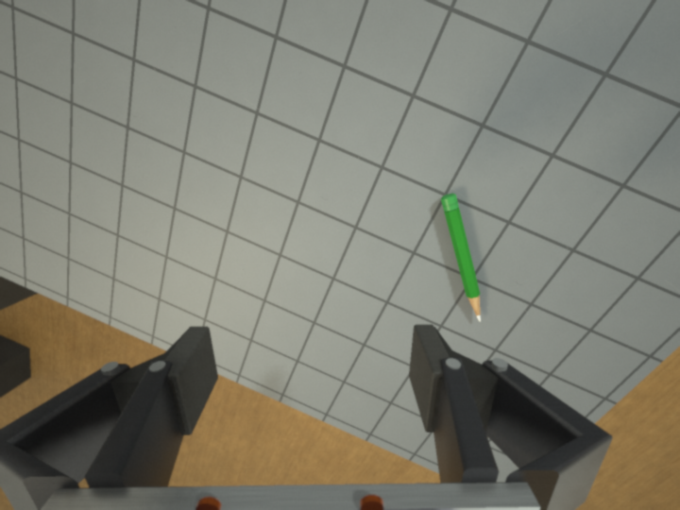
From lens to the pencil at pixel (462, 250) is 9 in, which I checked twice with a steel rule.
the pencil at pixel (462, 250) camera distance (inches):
9
